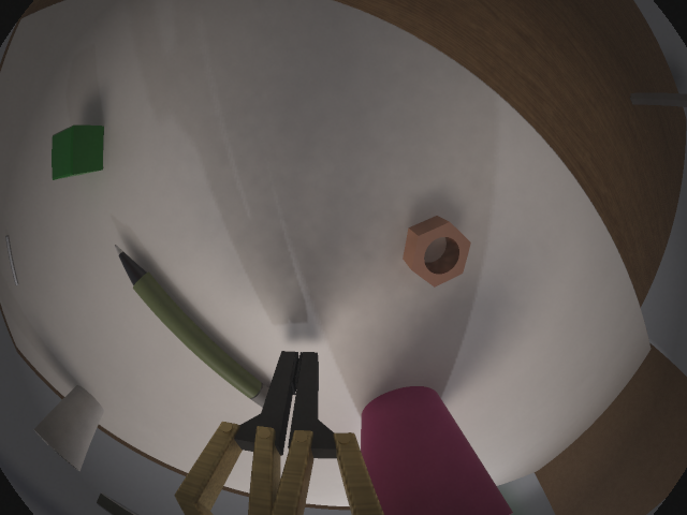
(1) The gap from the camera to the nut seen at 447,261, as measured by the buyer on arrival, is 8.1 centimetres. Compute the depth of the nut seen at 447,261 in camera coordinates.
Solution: 8.1 centimetres.
